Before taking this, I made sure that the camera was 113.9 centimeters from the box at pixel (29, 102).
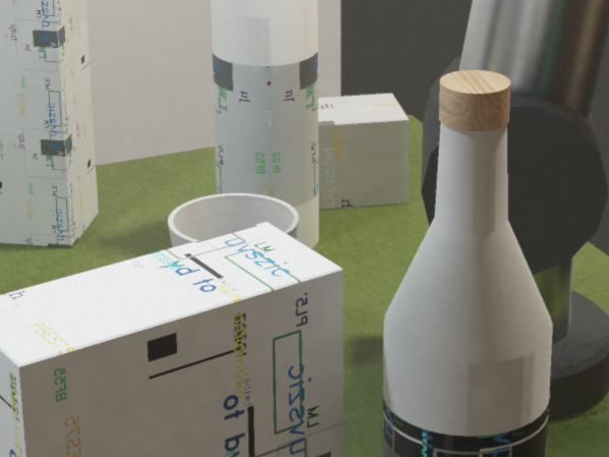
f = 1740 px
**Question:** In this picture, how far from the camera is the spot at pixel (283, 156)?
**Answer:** That's 113 centimeters.

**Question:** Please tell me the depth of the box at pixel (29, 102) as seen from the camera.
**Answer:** The answer is 113.9 centimeters.

